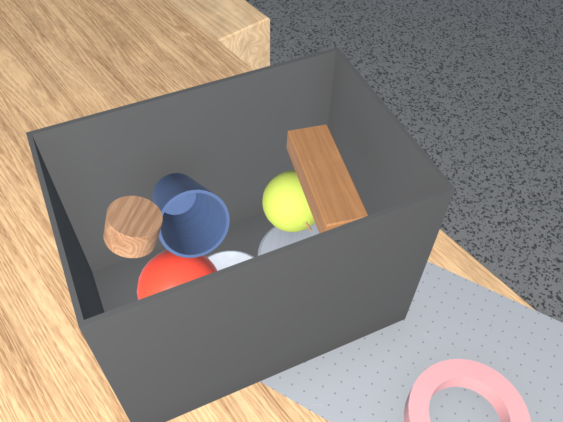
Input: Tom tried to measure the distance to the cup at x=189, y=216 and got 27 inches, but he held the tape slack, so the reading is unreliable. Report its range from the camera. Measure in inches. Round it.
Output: 24 inches
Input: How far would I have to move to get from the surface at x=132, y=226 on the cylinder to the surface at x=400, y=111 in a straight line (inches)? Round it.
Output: 59 inches
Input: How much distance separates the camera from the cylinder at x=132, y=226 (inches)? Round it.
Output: 19 inches
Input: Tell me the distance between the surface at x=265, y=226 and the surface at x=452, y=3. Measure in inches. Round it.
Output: 73 inches
